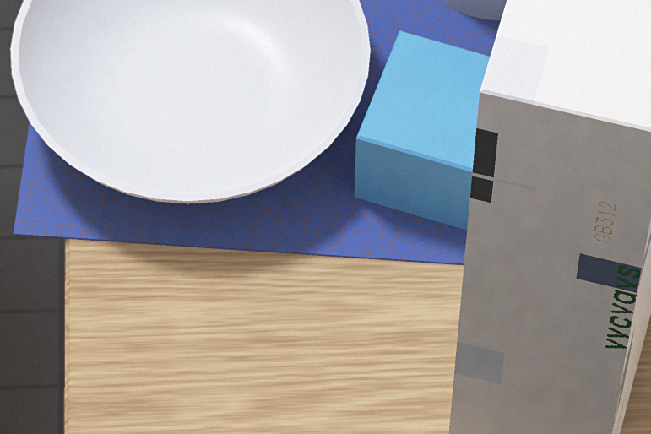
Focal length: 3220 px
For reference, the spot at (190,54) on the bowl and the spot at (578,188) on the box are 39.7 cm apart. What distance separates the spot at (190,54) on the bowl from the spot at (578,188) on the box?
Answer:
39.7 cm
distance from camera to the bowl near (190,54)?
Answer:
149.1 cm
